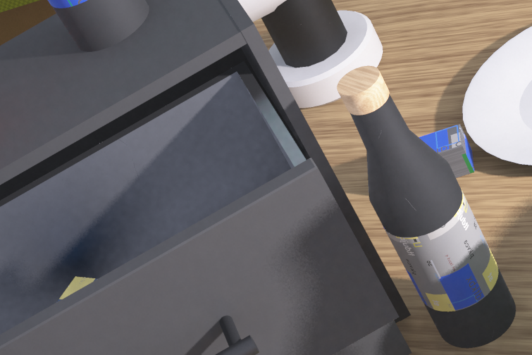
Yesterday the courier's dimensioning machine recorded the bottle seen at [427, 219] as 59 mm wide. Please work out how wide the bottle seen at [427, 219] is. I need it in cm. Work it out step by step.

Actual size = 5.9 cm (given)
So the width is 5.9 cm.
